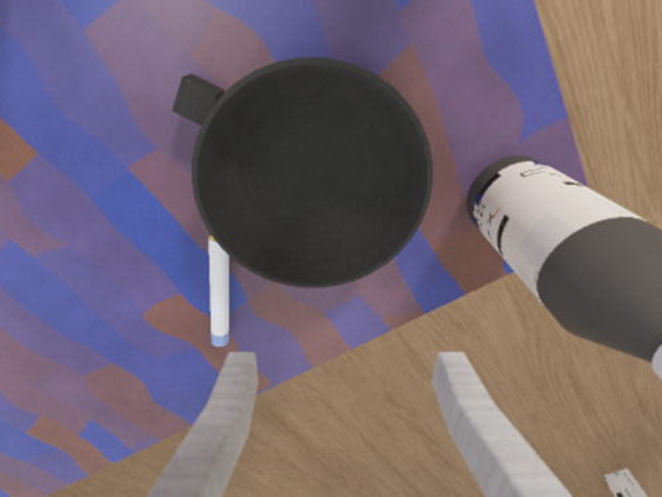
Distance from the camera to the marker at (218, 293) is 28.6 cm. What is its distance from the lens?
28.6 cm

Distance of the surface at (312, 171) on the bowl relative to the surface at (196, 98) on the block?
roughly 8.4 cm

